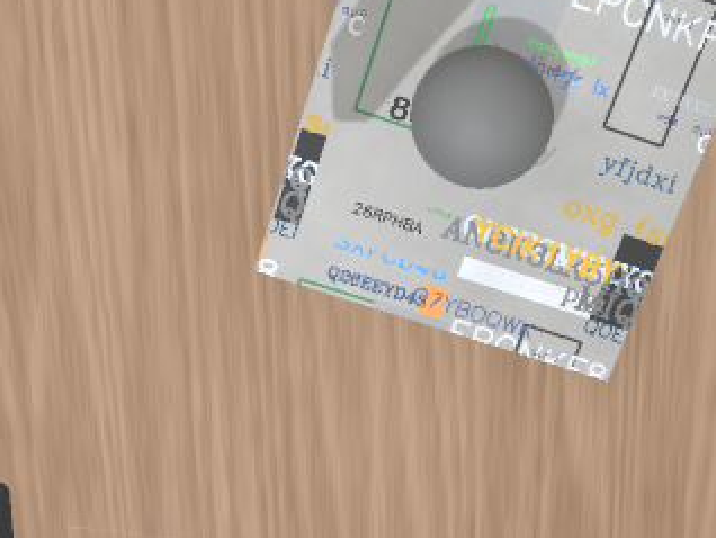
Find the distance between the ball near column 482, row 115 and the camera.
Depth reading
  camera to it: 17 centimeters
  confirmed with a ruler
17 centimeters

